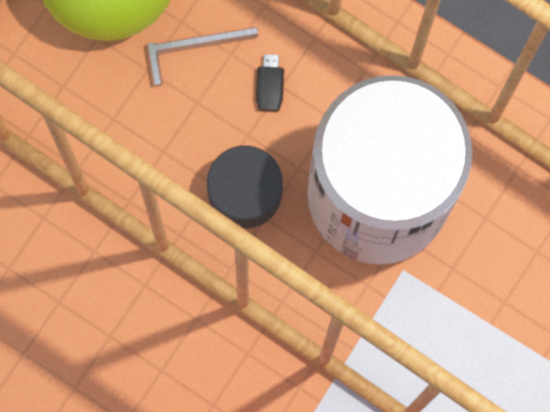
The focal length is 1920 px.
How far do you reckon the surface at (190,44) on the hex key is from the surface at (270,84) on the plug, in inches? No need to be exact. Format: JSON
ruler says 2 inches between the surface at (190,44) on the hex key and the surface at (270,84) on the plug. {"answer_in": 2}
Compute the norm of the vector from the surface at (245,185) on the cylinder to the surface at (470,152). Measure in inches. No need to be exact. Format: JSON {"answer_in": 6}
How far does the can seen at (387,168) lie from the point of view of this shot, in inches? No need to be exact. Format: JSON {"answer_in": 38}
